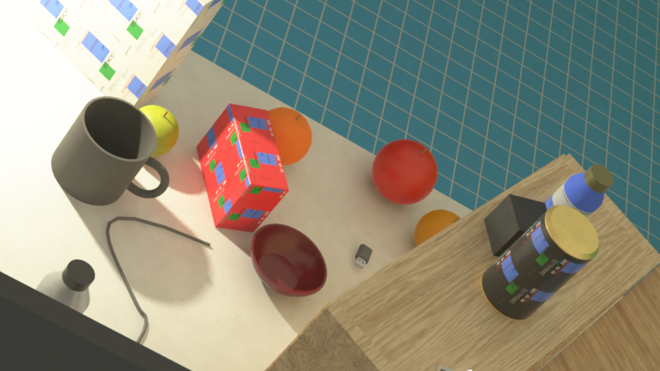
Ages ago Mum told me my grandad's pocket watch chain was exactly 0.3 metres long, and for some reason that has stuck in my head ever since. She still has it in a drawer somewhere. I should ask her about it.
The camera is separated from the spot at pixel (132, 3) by 1.9 metres.
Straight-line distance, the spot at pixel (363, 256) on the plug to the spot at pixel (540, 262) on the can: 0.4 metres.
